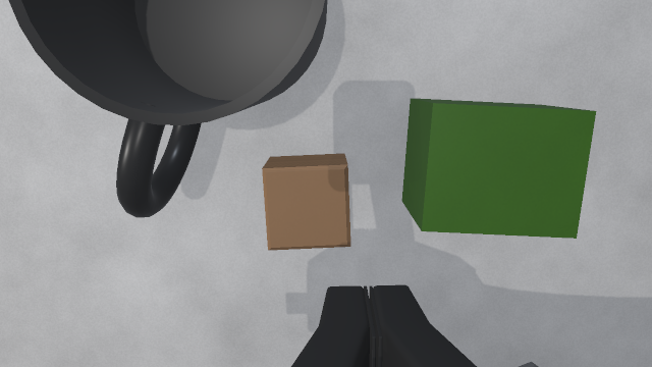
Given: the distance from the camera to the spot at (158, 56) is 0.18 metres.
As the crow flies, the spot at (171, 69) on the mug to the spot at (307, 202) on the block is 0.07 metres.
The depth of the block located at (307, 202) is 0.17 metres.
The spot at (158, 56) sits 0.18 metres from the camera.
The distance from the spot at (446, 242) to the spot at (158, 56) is 0.13 metres.
